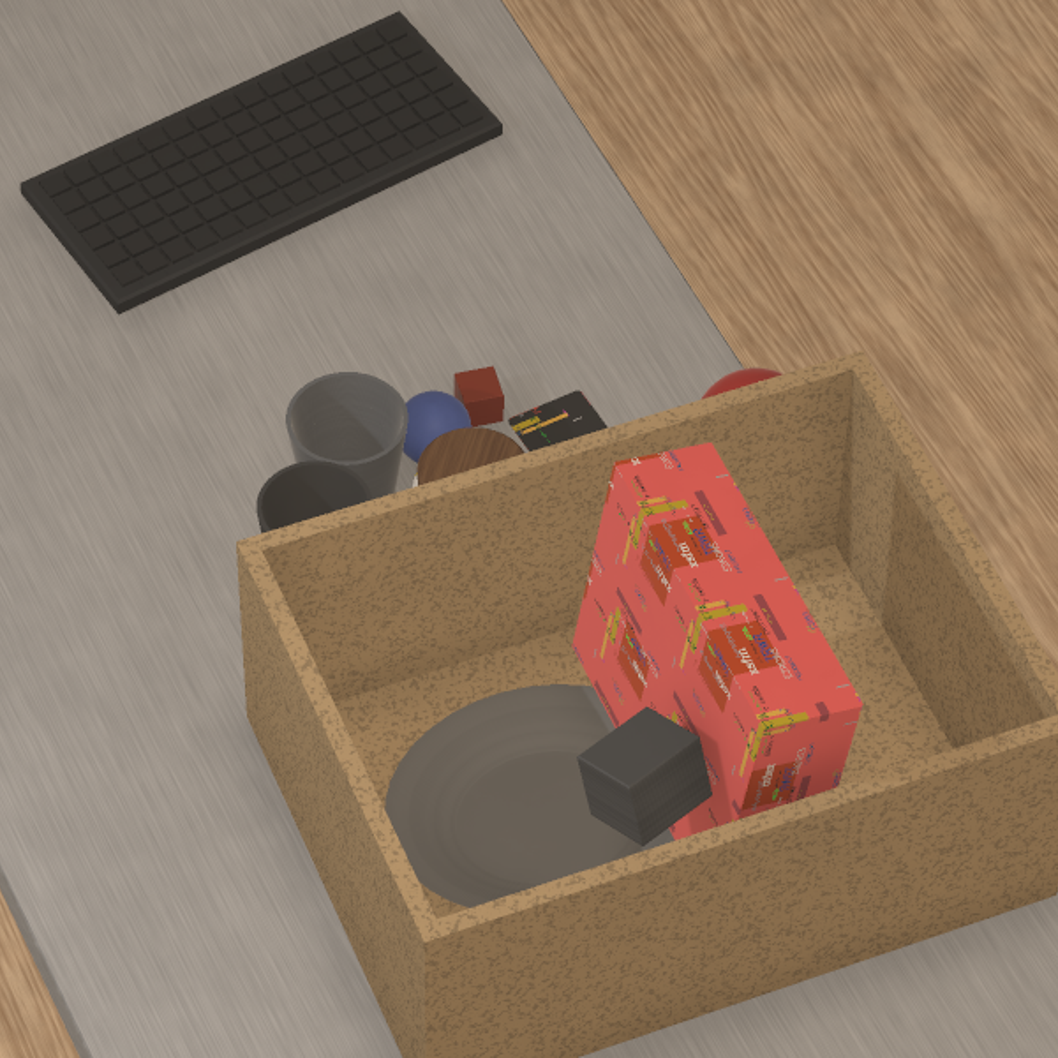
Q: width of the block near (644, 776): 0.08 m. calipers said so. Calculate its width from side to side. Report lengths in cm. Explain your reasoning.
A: Real size = 8.0 cm (from the question)
Answer: 8.0 cm
